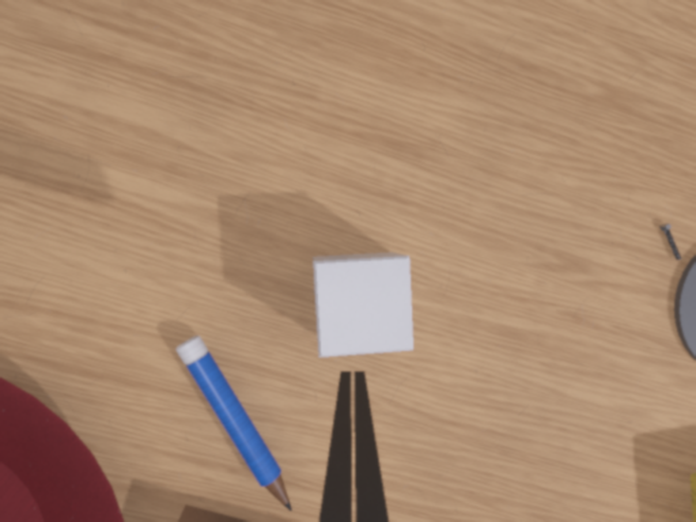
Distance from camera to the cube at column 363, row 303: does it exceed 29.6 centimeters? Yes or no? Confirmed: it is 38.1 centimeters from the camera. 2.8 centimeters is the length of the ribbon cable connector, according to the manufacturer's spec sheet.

yes

